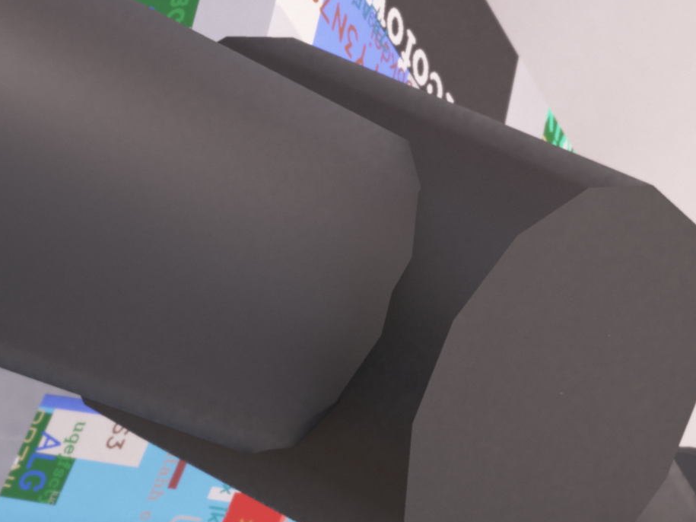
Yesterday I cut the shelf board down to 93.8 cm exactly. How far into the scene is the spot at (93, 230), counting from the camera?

Roughly 51.5 cm.

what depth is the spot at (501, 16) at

Roughly 91.8 cm.

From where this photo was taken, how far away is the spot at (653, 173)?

Roughly 86.4 cm.

